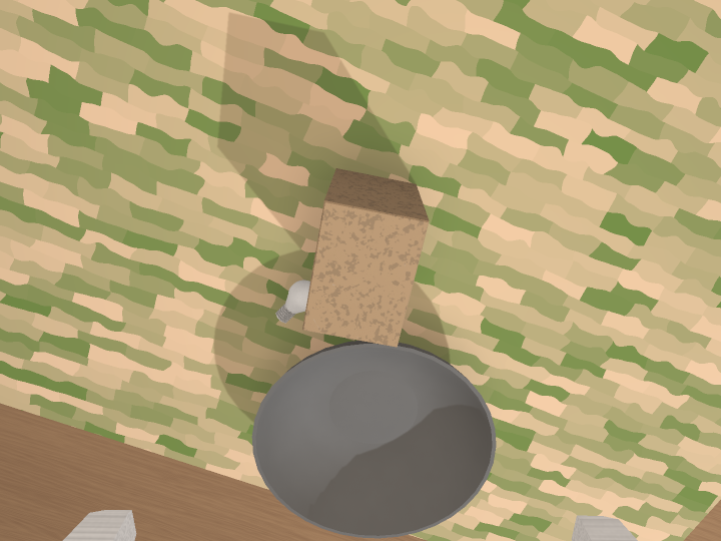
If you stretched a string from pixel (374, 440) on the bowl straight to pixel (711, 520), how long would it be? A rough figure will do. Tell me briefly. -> 169 cm or so.
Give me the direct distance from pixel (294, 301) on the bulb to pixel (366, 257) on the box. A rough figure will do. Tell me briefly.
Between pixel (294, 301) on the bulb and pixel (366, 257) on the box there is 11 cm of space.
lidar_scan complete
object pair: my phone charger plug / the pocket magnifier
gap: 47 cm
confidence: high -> It comes to 11 cm.
